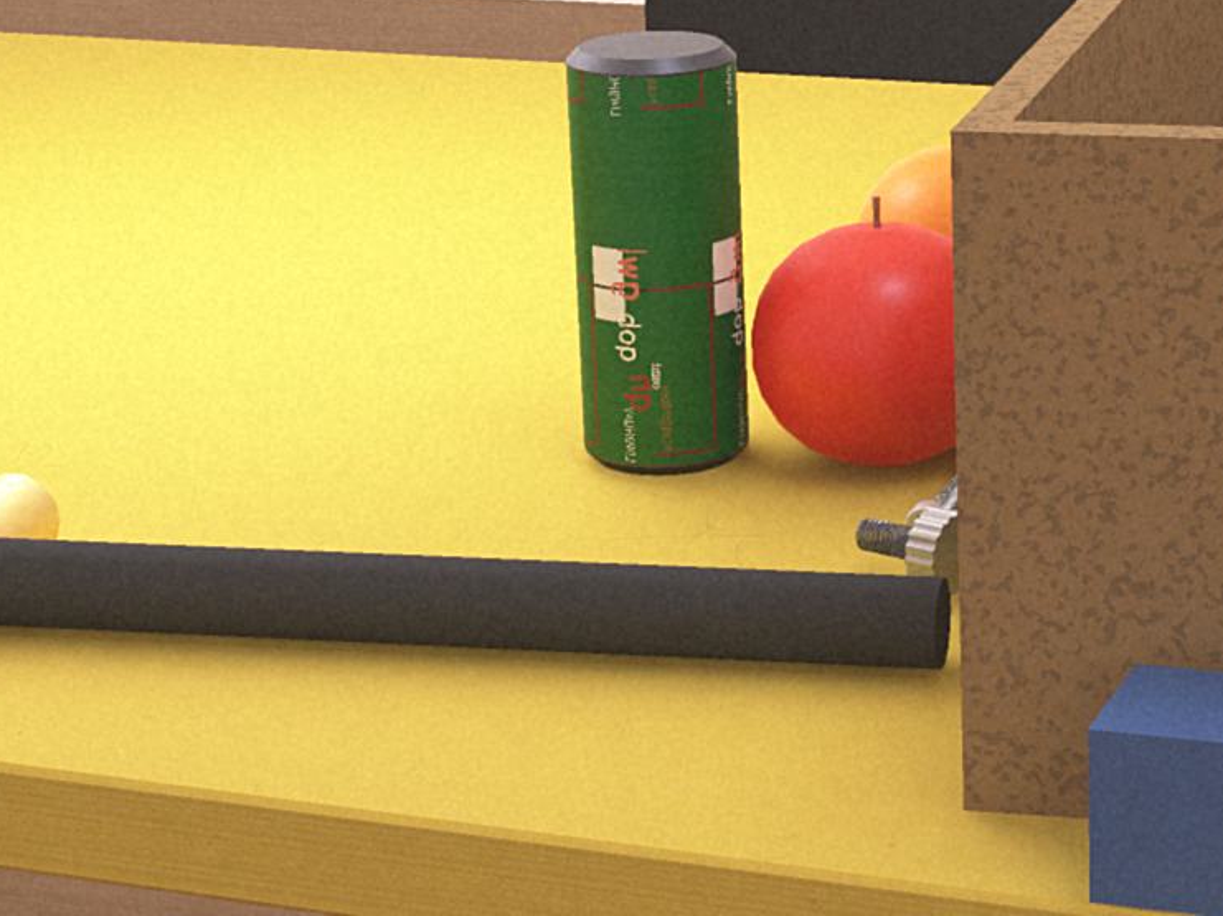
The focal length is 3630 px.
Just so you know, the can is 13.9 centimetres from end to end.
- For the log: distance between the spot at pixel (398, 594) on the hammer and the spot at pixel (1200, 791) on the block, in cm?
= 27
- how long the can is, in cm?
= 13.9
